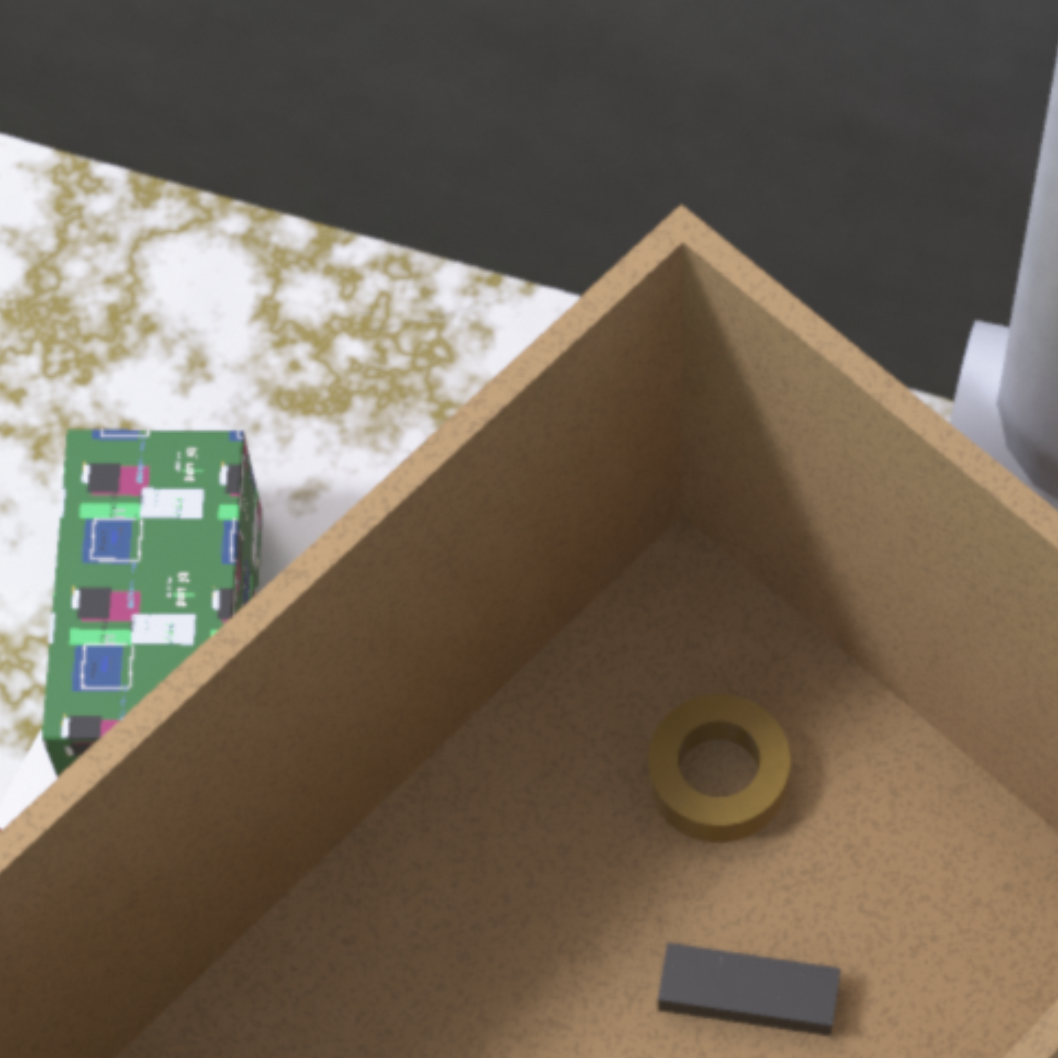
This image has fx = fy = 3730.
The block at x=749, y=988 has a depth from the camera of 141 cm.
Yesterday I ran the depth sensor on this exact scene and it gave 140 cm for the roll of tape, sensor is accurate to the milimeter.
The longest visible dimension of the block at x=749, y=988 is 6 cm.
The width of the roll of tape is 5 cm.
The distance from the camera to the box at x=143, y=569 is 136 cm.
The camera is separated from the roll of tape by 140 cm.
